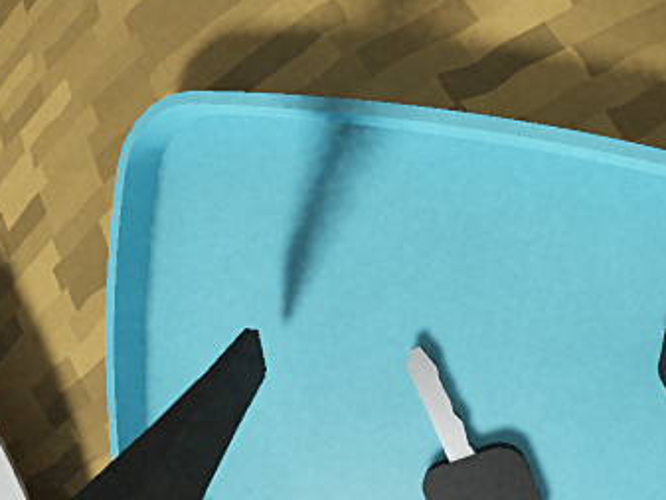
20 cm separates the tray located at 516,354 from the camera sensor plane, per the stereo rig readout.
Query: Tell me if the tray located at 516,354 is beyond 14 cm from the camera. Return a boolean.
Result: True
